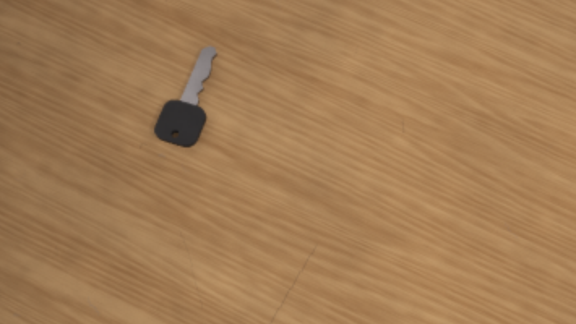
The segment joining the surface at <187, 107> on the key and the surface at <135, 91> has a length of 3cm.
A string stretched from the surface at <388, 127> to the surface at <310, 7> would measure 8cm.
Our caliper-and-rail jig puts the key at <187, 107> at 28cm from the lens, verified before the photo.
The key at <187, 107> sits 28cm from the camera.
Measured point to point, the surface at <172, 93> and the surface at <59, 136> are 6cm apart.
